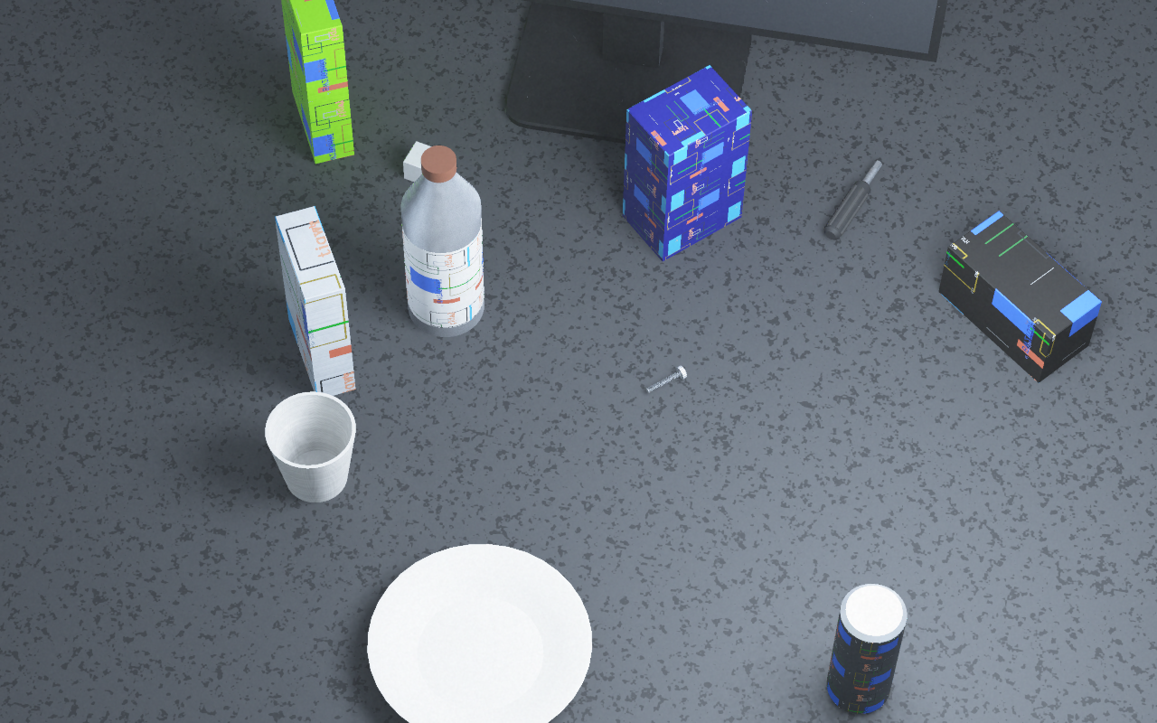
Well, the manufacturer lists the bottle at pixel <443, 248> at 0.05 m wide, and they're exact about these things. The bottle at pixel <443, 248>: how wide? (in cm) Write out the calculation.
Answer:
True size ≈ 5.0 cm, as given
So the width is 5.0 cm.
